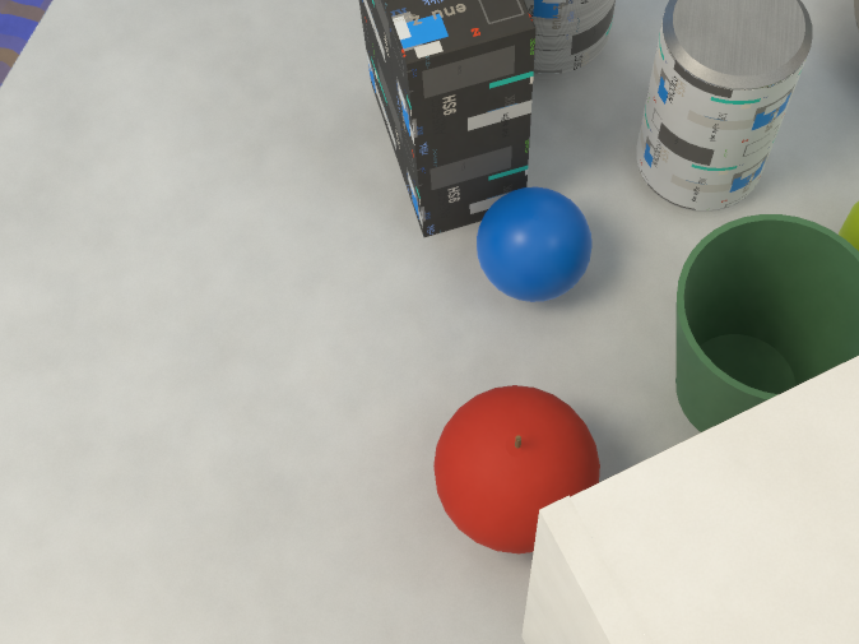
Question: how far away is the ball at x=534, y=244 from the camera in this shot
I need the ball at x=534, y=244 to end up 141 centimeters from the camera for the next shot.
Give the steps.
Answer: Actual size ≈ 5.5 cm
Endpoints: (477, 244), (591, 244)
Apparent size = 591 - 477 = 114 px
Focal length ≈ 1260 px
Depth = focal length · actual size / apparent size = 1260 · 5.5 / 114 = 60.8 cm
